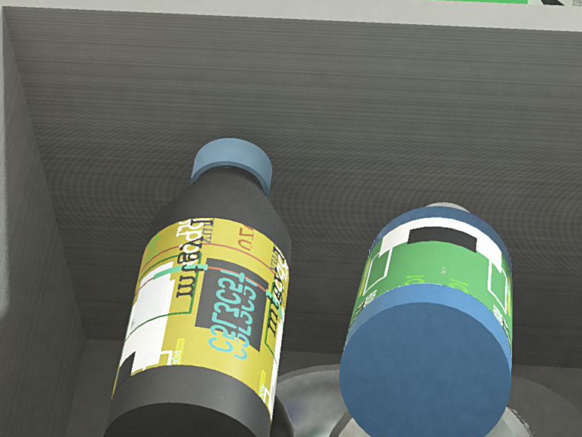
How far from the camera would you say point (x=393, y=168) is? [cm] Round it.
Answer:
58
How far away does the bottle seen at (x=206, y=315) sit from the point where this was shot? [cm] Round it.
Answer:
47
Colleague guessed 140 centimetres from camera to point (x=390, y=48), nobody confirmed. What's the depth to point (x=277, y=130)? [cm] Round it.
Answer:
57
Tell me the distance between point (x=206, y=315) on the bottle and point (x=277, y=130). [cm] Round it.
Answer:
12
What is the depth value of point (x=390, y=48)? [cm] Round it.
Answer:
53
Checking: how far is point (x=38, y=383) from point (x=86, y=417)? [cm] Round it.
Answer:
7
